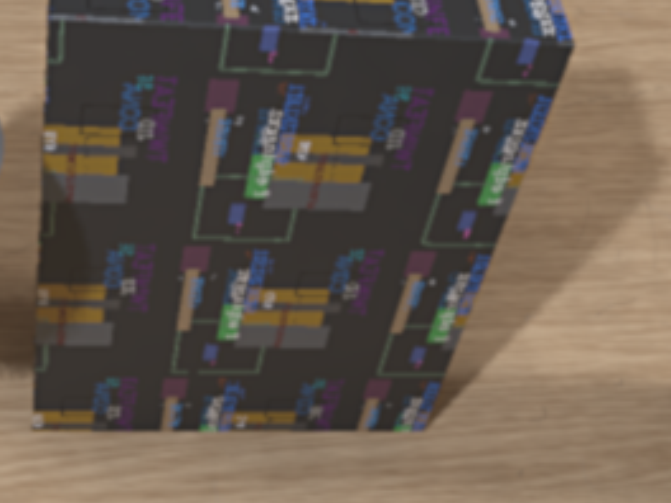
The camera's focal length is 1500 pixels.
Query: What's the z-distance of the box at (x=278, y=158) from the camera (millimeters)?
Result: 480 mm
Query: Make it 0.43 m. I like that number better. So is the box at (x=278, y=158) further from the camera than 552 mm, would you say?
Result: no
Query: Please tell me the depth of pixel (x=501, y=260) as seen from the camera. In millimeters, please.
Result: 688 mm
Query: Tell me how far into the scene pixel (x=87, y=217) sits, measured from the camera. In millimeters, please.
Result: 492 mm
